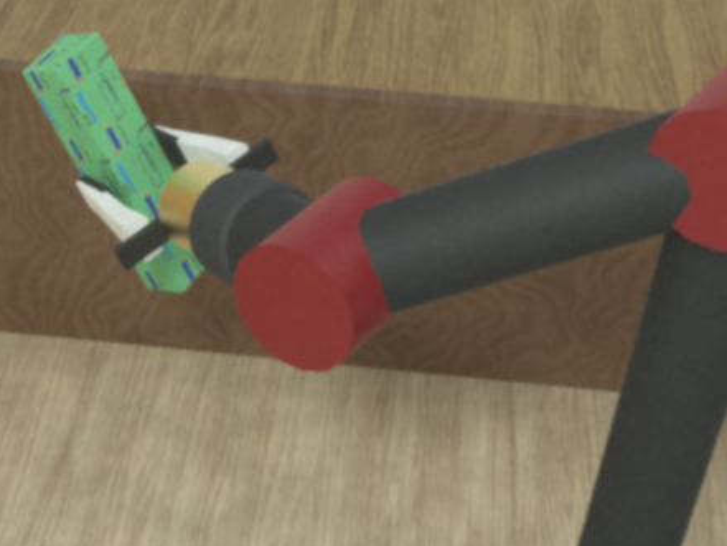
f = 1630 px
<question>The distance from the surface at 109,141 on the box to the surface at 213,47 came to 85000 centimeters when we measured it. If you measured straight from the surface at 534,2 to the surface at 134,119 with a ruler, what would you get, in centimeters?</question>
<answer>about 336.1 centimeters</answer>
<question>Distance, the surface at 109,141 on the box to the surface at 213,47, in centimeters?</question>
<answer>That 85000 centimeters doesn't fit this picture. I'd estimate 300.8 centimeters.</answer>
